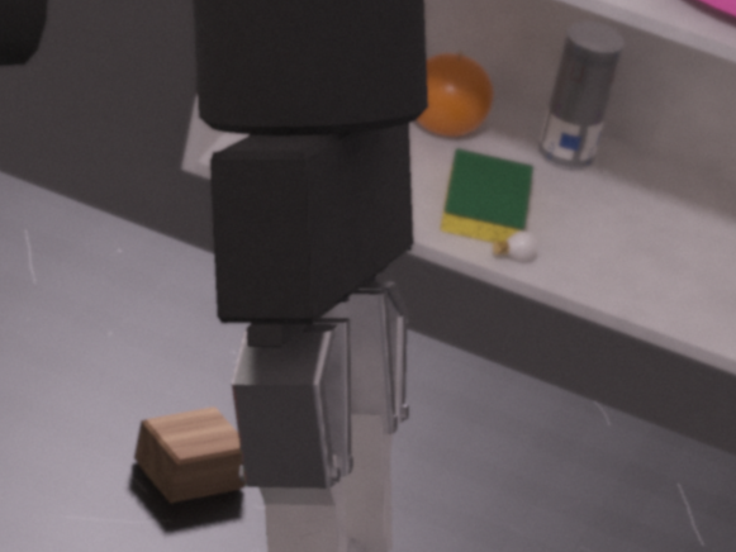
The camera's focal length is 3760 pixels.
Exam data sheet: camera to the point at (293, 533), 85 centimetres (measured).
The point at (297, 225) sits 81 centimetres from the camera.
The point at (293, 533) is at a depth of 85 centimetres.
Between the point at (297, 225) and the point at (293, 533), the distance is 8 centimetres.
